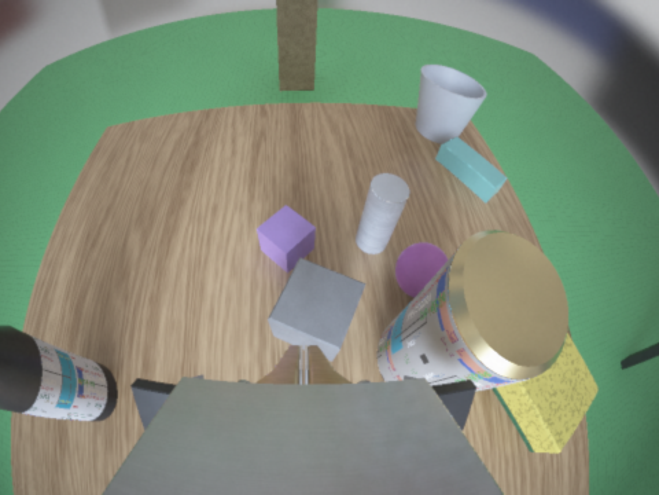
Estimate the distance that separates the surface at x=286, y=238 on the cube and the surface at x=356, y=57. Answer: About 103.6 inches
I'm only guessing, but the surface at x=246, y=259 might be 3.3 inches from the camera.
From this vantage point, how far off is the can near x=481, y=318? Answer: About 3.6 inches
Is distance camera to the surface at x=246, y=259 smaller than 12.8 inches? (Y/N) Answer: Y
